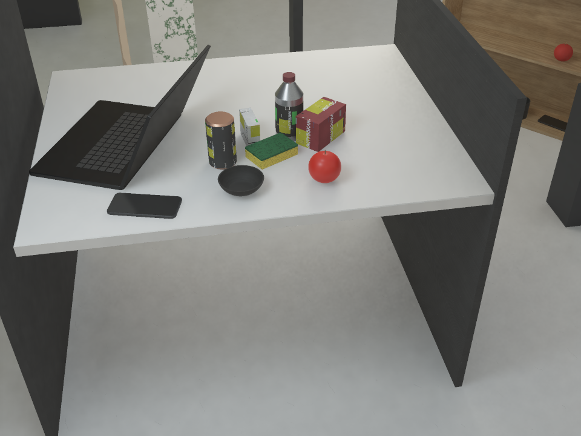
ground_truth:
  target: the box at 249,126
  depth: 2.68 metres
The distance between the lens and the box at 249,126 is 2.68 metres.
